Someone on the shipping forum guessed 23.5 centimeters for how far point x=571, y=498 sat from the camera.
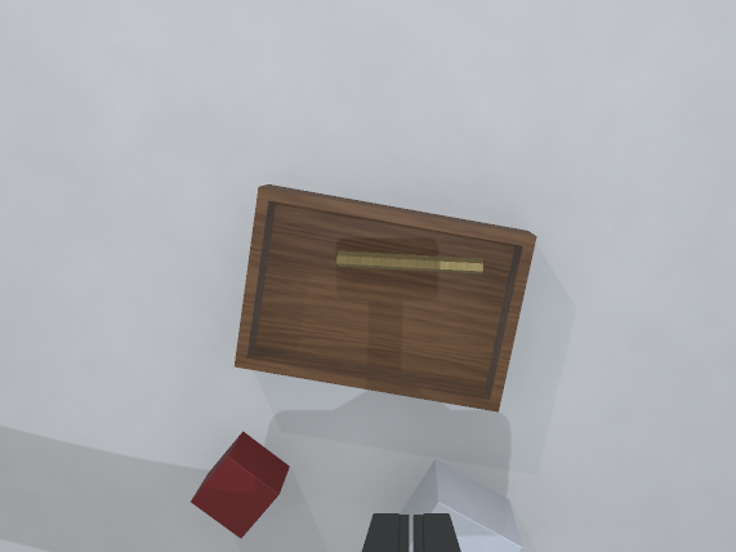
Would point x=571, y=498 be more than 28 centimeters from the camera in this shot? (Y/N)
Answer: Y
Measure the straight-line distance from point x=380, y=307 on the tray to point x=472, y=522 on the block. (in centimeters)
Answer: about 10.7 centimeters
